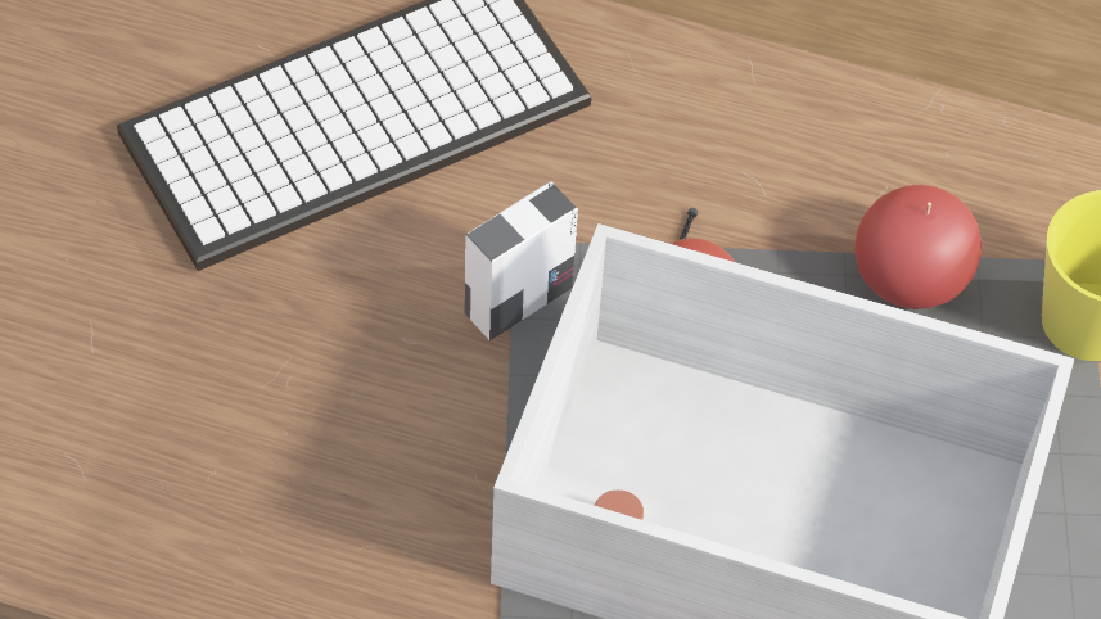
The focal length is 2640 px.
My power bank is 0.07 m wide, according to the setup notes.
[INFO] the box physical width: 0.09 m.
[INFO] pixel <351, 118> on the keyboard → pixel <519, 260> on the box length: 0.2 m.
